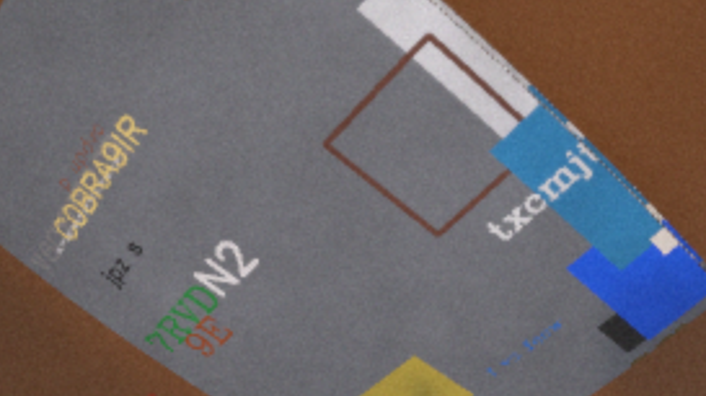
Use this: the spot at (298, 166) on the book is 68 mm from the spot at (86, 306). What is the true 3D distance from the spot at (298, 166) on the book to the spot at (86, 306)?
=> 68 mm
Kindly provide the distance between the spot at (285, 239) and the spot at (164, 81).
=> 40 mm
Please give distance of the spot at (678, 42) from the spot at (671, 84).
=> 9 mm
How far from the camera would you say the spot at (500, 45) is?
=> 118 mm
